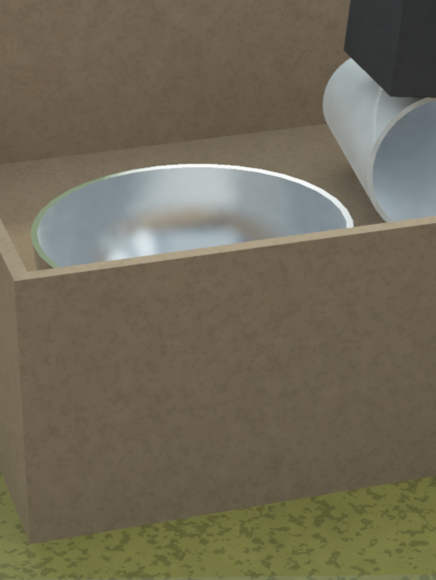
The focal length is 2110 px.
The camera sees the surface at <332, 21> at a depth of 1.24 metres.
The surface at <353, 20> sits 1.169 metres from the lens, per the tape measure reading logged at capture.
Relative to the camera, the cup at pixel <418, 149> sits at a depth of 1.232 metres.
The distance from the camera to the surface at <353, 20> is 1.169 metres.
